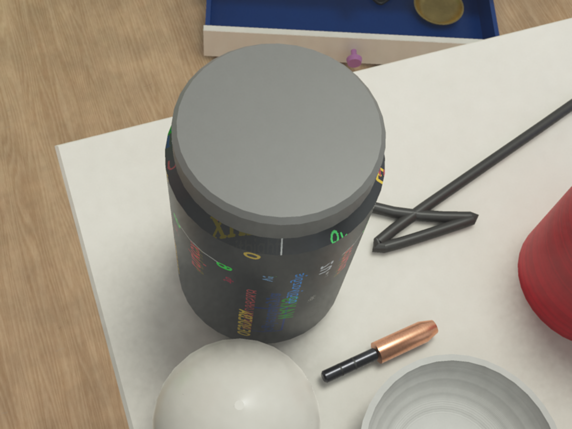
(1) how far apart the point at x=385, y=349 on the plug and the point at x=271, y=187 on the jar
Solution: 141 mm
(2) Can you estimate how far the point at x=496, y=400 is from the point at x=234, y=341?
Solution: 133 mm
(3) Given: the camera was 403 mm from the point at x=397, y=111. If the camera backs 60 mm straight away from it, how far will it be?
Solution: 463 mm
